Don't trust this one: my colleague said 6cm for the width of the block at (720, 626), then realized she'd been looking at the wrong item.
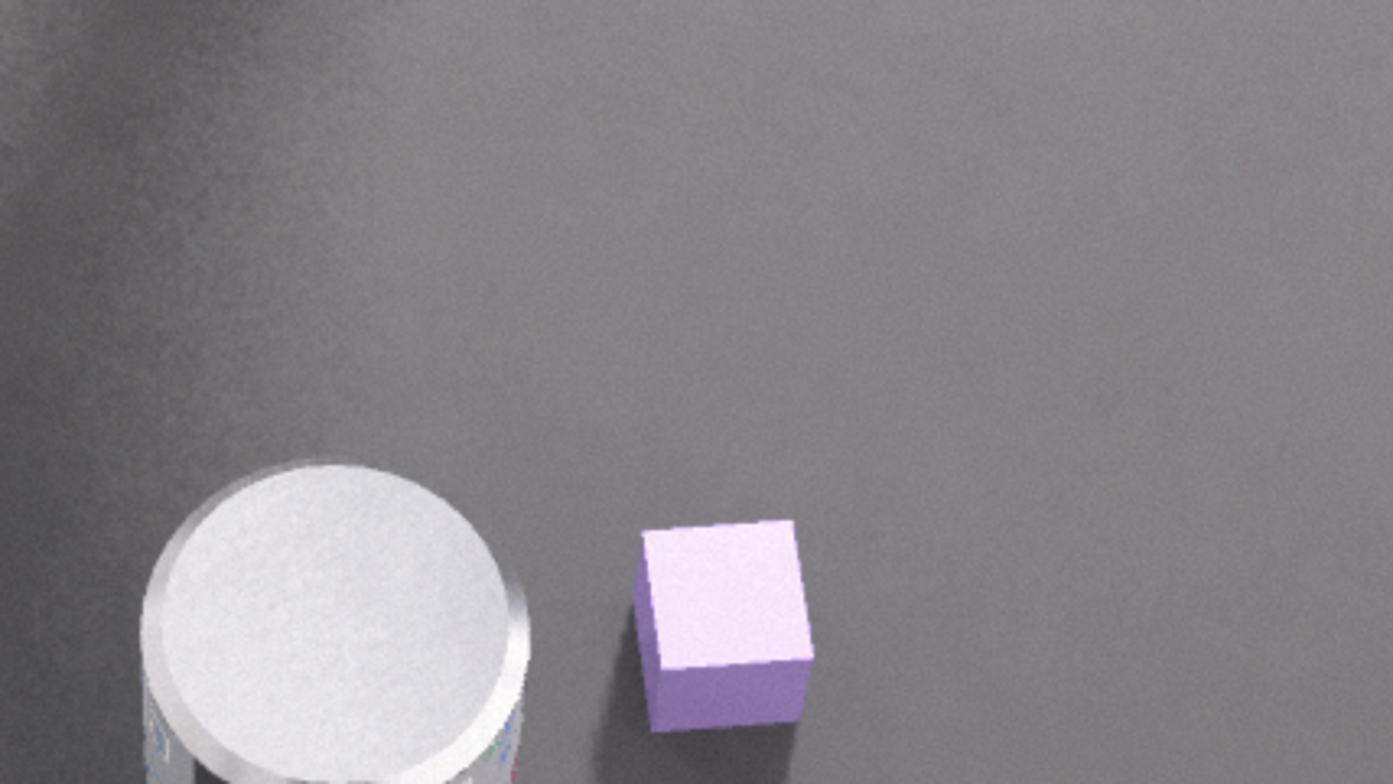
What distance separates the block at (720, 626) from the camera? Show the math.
True size ≈ 3.5 cm
Endpoints: (639, 633), (804, 619)
Size in the image = √((804 − 639)² + (633 − 619)²) = 166 px
Focal length ≈ 4780 px
Distance from the camera = focal length × true size / size in the image = 4780 × 3.5 / 166 = 100.8 cm
